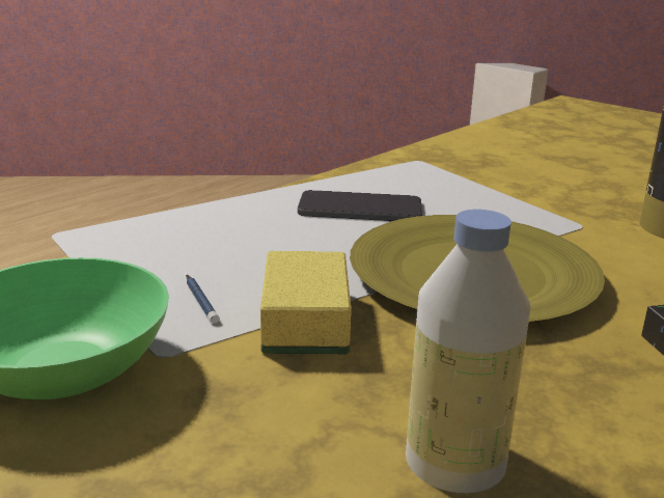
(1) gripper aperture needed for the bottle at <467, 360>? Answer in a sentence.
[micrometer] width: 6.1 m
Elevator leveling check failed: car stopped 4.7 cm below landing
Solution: It looks closer to 6.1 cm, so I'd double-check that 6.1 m.
